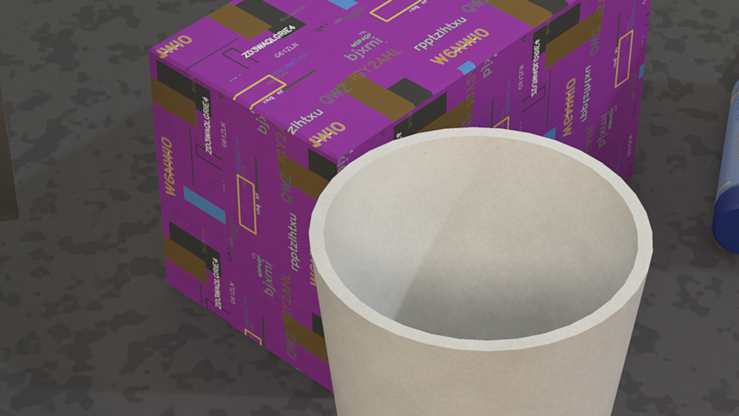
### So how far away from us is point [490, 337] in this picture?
Around 496 mm

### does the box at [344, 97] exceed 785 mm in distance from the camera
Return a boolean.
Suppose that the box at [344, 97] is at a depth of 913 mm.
True

